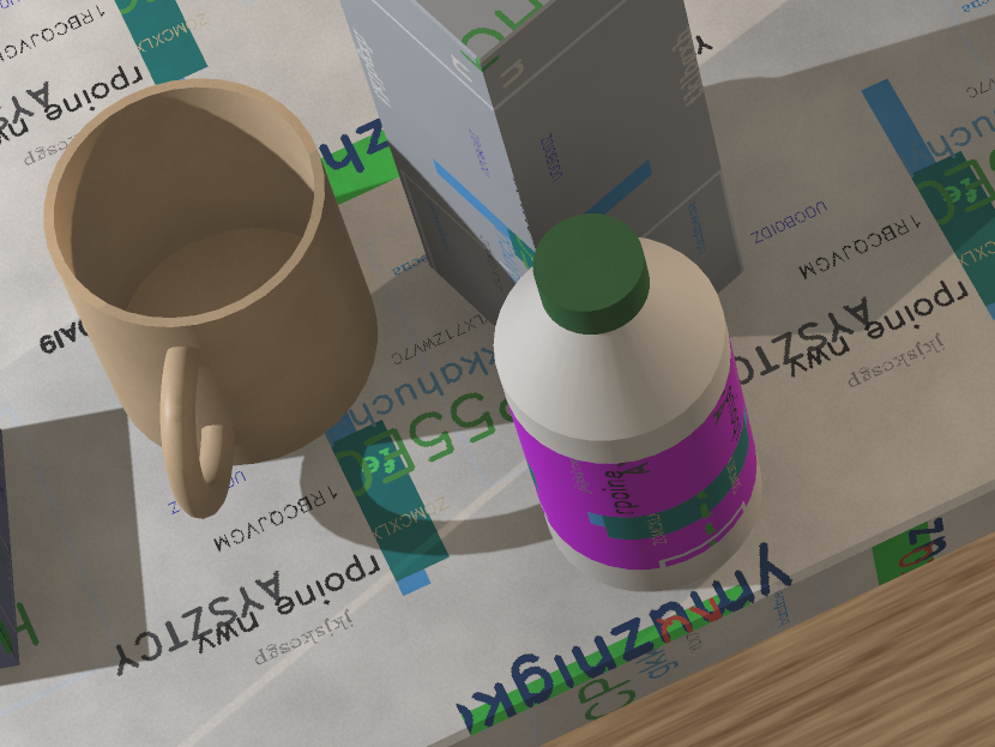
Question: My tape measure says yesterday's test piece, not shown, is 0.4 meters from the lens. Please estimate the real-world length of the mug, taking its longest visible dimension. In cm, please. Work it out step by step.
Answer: Distance ≈ 141.8 cm
Endpoints: (131, 93), (300, 447)
Apparent span = √((300 − 131)² + (447 − 93)²) = 392 px
Focal length ≈ 4850 px
Physical span = distance × apparent span / focal length = 141.8 × 392 / 4850 = 11.5 cm
